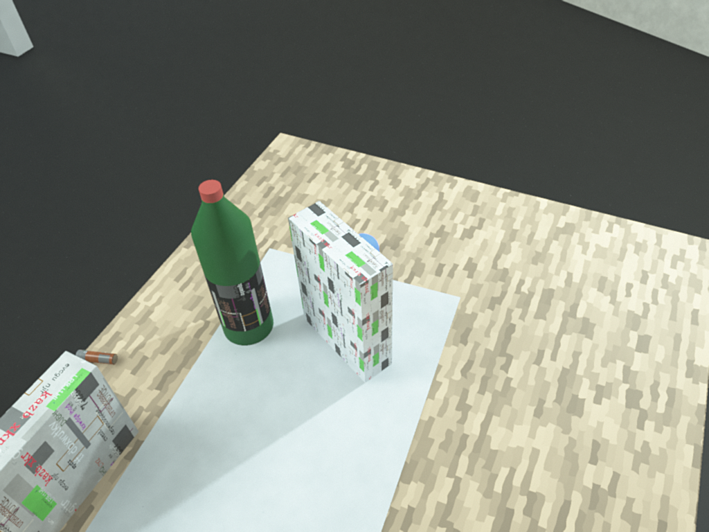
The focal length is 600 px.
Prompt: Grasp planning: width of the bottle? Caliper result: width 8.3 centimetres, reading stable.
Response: 8.3 centimetres

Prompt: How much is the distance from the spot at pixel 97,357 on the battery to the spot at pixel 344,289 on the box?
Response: about 45.6 centimetres

